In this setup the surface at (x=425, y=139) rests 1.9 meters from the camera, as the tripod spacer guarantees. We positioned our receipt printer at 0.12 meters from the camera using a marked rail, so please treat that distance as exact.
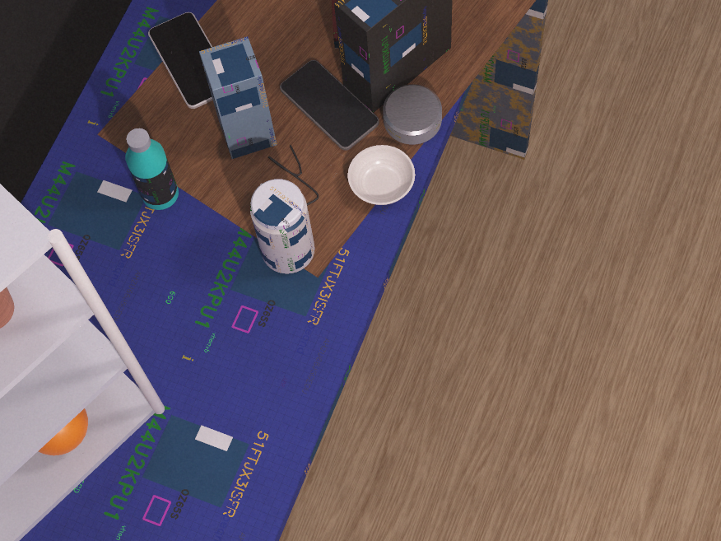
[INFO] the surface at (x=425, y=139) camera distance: 1.9 meters.
